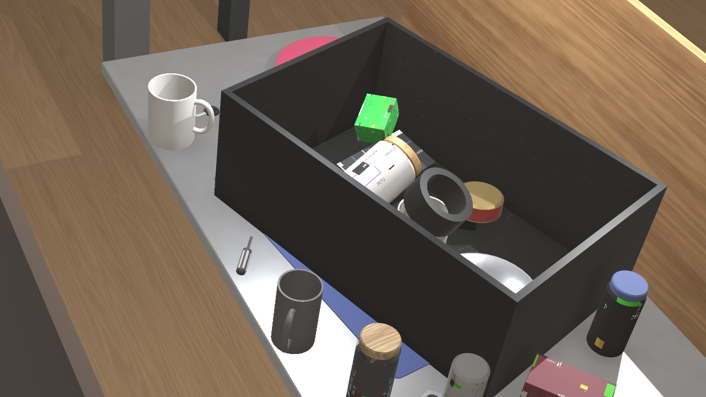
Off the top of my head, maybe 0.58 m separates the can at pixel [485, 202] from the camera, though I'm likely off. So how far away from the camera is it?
~1.84 m
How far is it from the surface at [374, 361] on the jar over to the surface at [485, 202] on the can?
~0.48 m
